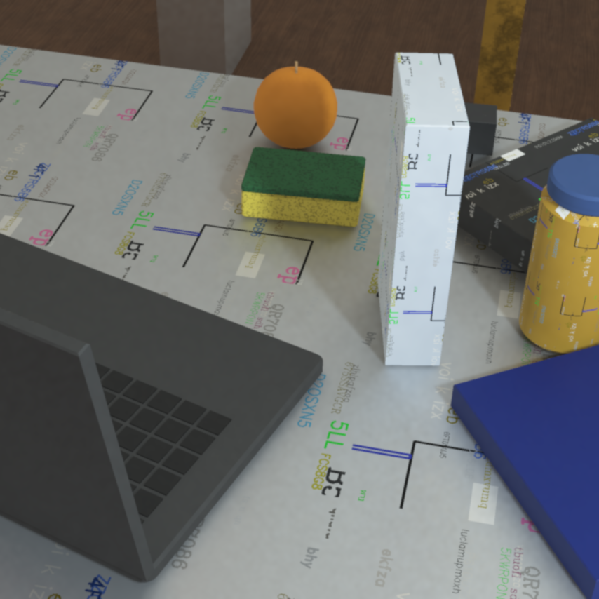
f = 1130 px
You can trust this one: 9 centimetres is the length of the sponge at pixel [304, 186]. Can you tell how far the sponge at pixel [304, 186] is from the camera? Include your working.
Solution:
Real size = 9.0 cm (your figure)
Edge pixels: (243, 180), (362, 192)
Size in pixels = √((362 − 243)² + (192 − 180)²) = 120 px
Depth = focal length × real size / size in pixels = 1130 × 9.0 / 120 = 84.8 cm
